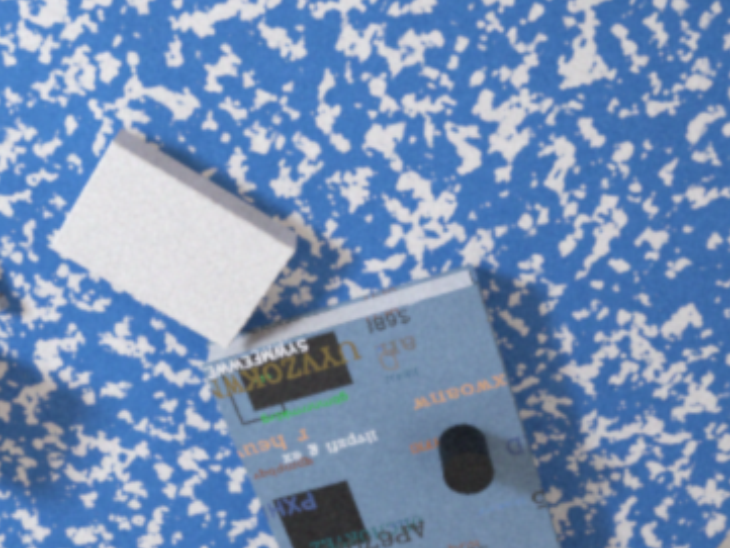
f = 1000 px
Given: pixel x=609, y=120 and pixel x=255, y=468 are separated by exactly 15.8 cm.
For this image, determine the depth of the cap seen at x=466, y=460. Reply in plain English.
Along the camera's viewing axis, the cap seen at x=466, y=460 is 31.7 cm out.
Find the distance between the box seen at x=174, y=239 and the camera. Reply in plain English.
Measured from the camera, the box seen at x=174, y=239 is 30.2 cm away.
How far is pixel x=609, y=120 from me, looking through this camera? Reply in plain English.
Pixel x=609, y=120 is at a depth of 30.8 cm.
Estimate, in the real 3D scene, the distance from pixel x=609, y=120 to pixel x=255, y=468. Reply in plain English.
The 3D distance between pixel x=609, y=120 and pixel x=255, y=468 comes to 15.8 cm.
